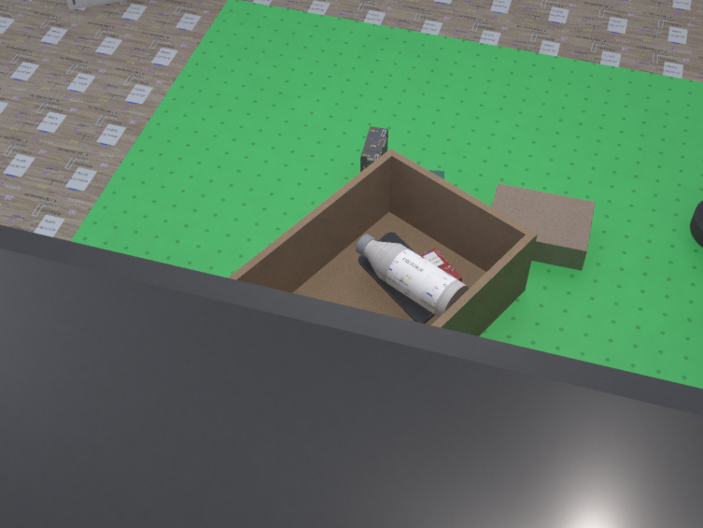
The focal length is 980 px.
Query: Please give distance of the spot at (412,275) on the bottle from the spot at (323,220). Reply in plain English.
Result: 6.1 inches
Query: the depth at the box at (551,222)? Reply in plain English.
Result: Looks like 57.1 inches.
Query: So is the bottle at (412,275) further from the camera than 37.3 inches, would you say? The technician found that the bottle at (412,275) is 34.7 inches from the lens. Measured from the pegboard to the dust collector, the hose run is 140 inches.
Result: no
